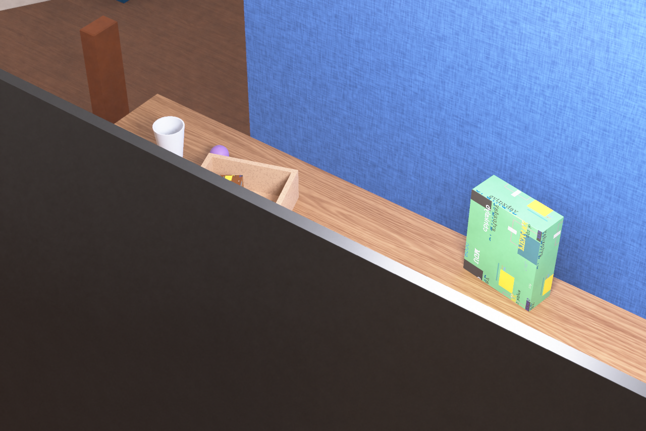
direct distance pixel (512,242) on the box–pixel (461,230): 2.4 ft
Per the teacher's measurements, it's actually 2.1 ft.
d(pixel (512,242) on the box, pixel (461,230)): 2.1 ft
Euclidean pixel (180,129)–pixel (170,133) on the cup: 0.2 ft
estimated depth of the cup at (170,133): 7.5 ft
